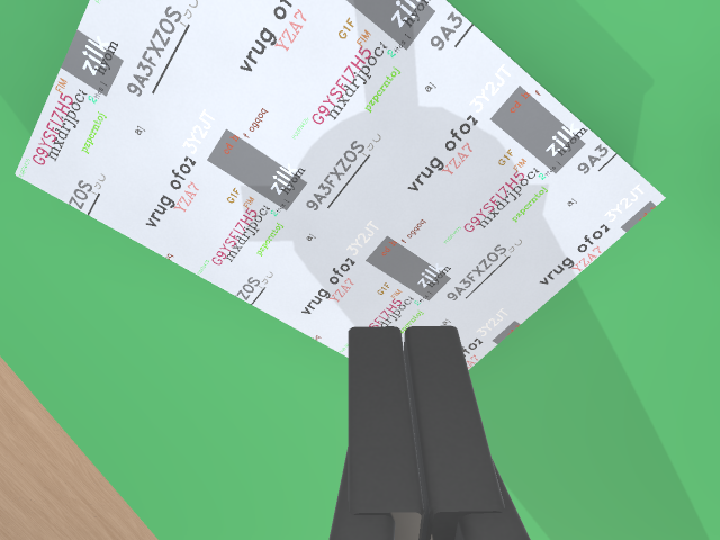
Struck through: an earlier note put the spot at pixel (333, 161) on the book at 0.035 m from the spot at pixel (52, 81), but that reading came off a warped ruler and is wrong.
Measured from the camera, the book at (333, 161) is 0.167 m away.
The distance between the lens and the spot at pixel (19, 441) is 1.276 m.
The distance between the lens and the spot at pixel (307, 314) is 0.199 m.
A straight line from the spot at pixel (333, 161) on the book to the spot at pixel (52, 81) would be 0.095 m long.
